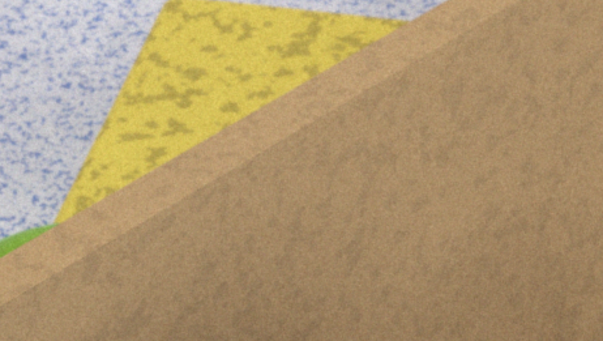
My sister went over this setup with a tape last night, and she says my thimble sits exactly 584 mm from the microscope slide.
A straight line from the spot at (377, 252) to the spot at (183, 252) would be 47 mm long.
